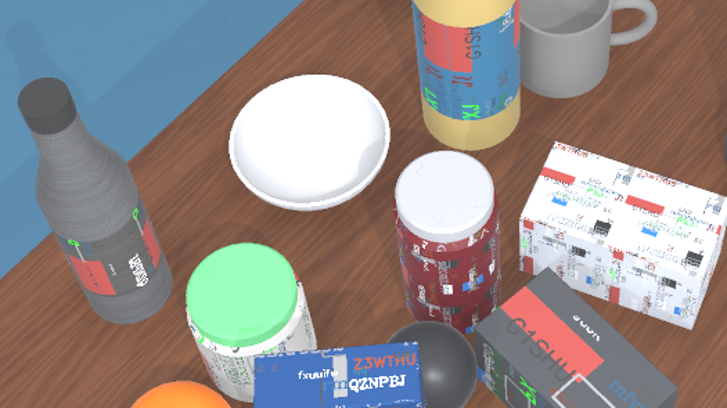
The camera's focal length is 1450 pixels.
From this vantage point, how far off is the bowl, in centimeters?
~110.9 centimeters
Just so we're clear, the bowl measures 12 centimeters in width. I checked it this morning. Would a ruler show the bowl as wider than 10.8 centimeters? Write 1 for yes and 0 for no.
1
